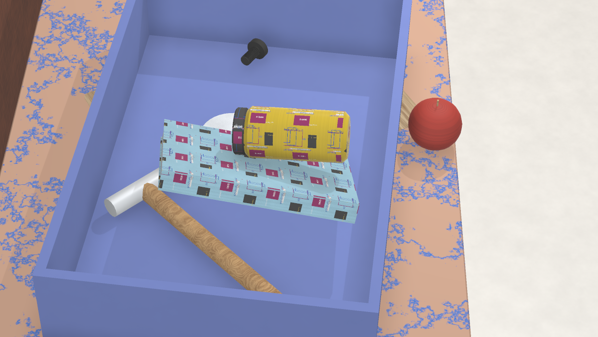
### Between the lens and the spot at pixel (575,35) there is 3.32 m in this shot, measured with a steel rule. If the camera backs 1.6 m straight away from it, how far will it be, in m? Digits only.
4.92

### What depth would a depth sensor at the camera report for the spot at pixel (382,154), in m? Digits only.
1.95

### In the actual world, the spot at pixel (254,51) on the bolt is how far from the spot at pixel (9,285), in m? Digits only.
0.53

